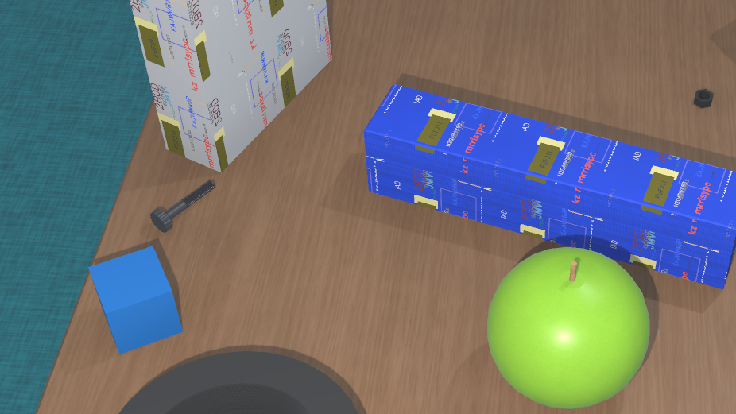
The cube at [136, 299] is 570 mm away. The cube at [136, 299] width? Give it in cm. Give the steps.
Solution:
Distance ≈ 57.0 cm (as stated)
Edge pixels: (103, 311), (169, 287)
Size in the image = sqrt((169 - 103)^2 + (311 - 287)^2) = 70 px
Focal length ≈ 1290 px
True size = distance * size in the image / focal length = 57.0 * 70 / 1290 = 3.1 cm
